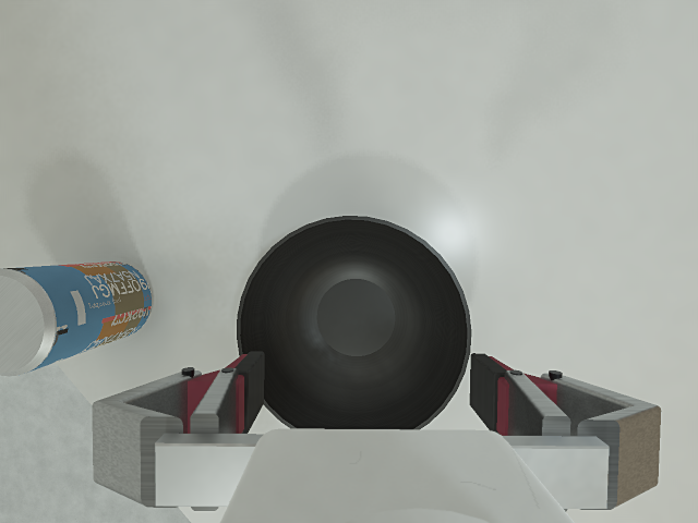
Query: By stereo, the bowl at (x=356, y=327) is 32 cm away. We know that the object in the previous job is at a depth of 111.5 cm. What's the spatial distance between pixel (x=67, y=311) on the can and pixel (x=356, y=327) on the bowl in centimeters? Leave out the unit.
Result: 21.7
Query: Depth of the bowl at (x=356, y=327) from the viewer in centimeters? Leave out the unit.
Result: 32
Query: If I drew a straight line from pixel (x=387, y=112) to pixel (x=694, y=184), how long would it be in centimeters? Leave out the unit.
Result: 26.3
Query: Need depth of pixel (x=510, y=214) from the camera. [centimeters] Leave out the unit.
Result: 30.8
